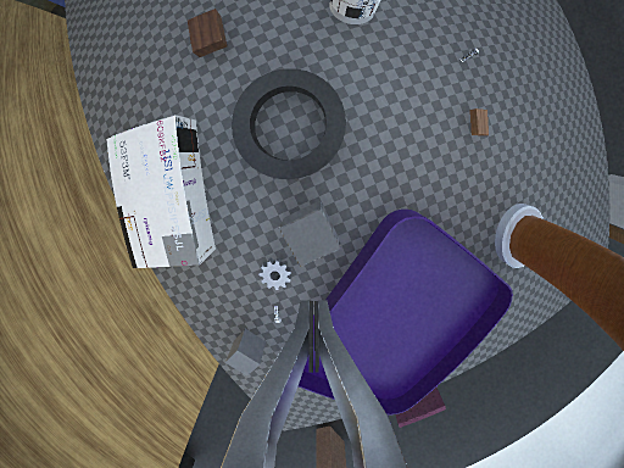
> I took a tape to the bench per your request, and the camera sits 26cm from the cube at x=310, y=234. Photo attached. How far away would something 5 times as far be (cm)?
130cm
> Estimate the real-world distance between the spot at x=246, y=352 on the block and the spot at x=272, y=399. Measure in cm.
~26.2cm
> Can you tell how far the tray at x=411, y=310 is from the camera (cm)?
~33.7cm
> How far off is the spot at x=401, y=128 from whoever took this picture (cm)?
~27.1cm
